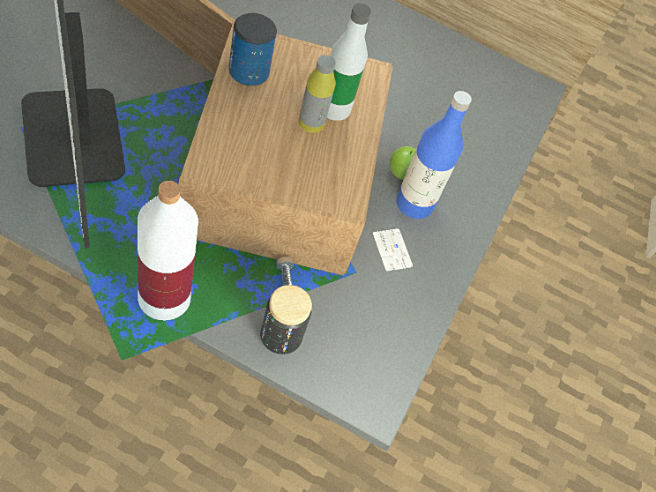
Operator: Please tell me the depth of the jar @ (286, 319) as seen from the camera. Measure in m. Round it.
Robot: 1.3 m
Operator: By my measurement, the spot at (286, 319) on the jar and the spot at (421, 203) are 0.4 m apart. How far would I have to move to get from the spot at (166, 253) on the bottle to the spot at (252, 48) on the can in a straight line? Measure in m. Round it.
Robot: 0.4 m
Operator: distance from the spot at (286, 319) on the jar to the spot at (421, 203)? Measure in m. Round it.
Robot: 0.4 m
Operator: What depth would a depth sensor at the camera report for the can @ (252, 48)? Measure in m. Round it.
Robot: 1.4 m
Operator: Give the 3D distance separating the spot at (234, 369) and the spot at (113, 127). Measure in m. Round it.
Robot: 1 m
